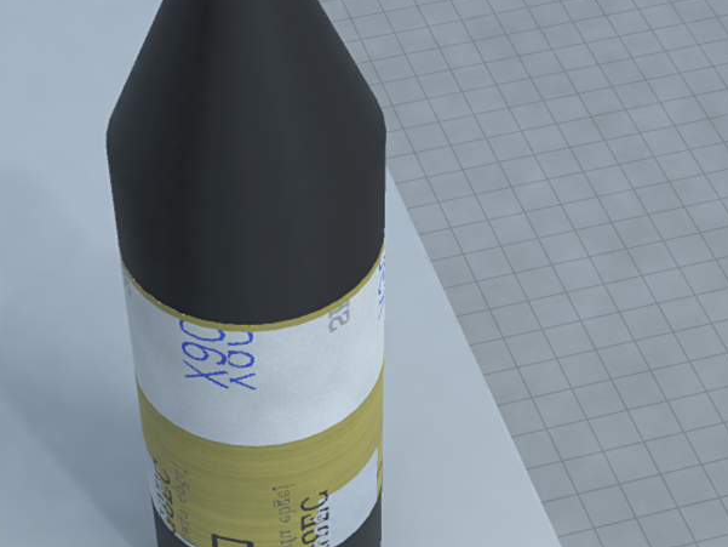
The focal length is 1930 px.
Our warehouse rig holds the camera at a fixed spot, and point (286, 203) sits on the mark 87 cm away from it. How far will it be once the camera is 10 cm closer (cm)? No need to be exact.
It works out to 77 cm.
